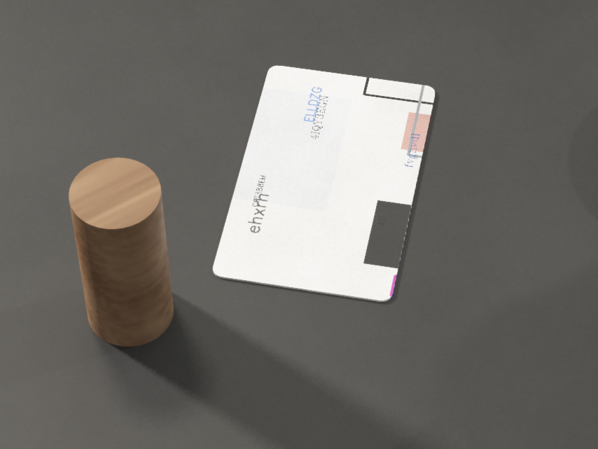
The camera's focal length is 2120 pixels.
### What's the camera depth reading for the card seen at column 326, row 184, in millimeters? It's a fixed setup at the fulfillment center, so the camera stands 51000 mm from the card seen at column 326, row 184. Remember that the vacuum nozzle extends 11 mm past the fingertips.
51000 mm can't be right. It looks like about 647 mm.

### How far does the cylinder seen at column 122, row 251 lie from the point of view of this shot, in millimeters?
about 577 mm

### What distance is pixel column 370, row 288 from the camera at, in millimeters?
about 622 mm

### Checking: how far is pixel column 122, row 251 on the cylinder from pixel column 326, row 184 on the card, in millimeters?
about 92 mm

